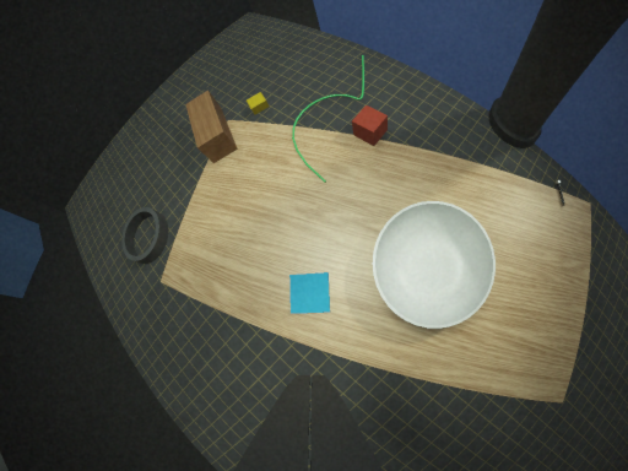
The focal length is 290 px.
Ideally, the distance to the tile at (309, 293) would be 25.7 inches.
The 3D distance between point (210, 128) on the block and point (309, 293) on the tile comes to 11.2 inches.
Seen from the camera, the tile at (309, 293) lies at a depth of 13.6 inches.
